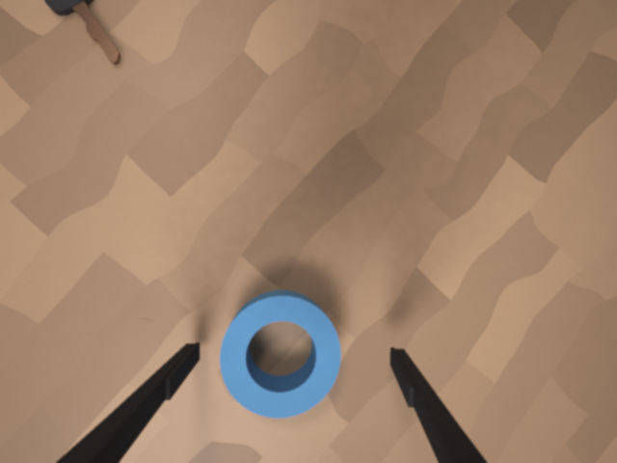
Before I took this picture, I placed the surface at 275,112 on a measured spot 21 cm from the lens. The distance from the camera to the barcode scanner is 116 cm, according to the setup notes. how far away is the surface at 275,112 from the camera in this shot 21 cm
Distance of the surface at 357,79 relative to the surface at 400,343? 17 cm
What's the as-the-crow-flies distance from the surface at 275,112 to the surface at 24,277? 18 cm
